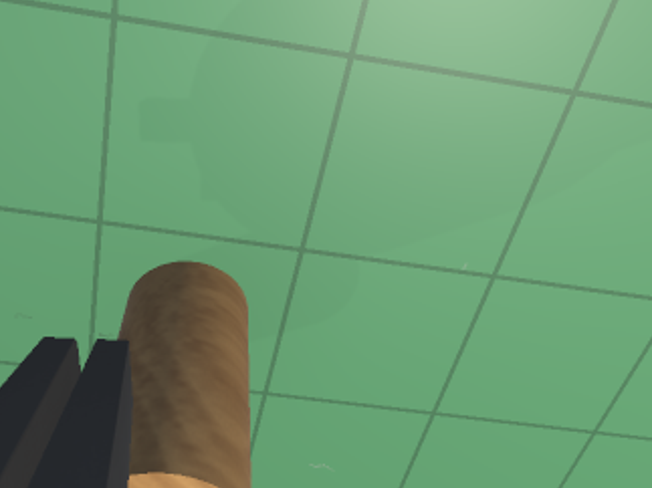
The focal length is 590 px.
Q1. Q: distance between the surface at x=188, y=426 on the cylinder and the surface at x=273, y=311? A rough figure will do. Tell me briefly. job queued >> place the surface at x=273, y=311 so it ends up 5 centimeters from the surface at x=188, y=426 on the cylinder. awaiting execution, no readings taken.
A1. Around 6 centimeters, point to point.

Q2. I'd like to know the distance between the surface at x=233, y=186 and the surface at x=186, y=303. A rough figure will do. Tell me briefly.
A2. Straight line: 3 centimeters.

